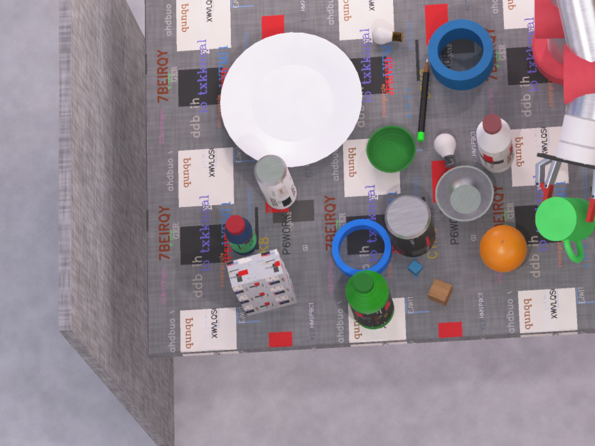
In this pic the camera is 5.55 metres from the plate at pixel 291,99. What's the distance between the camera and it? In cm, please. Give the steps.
Depth ≈ 555.0 cm (as stated)
There's nothing to calculate: the depth is 555.0 cm.
